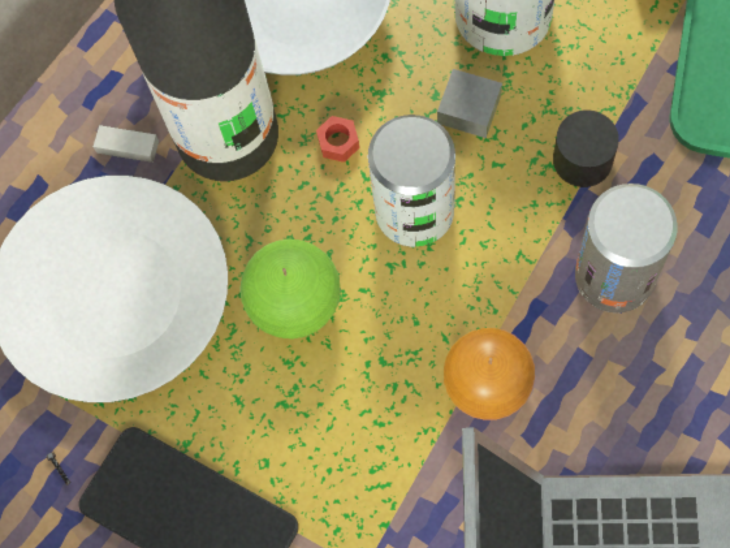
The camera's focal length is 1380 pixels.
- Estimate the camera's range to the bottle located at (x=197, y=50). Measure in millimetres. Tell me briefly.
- Around 957 millimetres.
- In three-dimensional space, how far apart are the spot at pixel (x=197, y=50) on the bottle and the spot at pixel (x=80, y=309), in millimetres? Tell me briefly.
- The distance is about 282 millimetres.
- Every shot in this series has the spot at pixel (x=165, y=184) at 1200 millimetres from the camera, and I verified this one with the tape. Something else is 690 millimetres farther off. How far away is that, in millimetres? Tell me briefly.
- That comes to 1890 millimetres.
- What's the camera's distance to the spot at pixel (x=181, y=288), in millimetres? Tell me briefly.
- 1164 millimetres from the camera.
